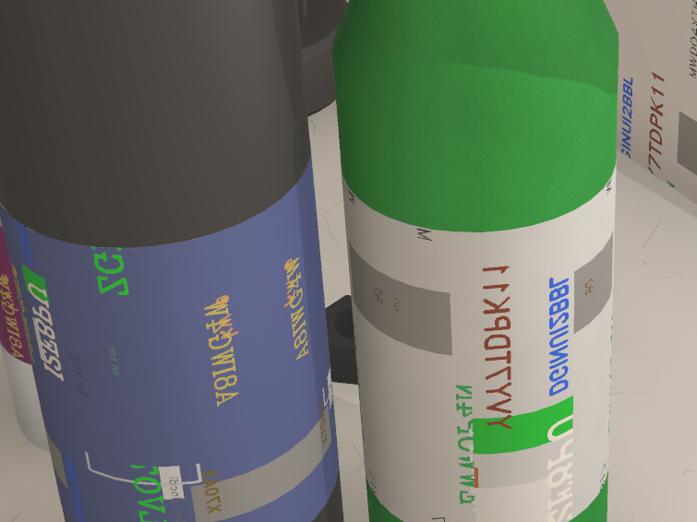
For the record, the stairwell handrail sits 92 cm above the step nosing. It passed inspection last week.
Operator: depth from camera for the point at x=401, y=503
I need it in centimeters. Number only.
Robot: 52.1
